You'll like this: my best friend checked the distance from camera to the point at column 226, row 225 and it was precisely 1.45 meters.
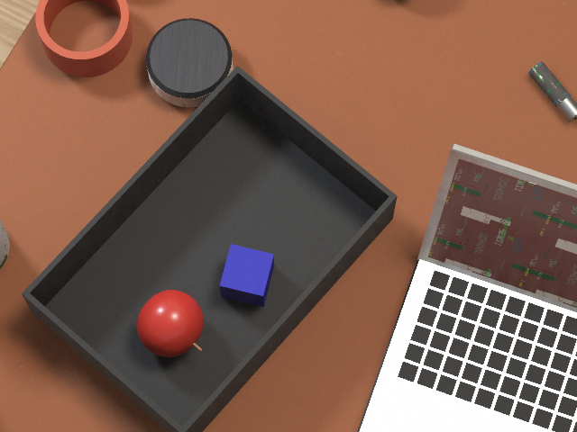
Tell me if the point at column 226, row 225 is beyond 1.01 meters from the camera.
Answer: yes
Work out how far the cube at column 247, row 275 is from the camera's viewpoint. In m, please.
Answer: 1.4
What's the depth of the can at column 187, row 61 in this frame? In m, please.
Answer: 1.46
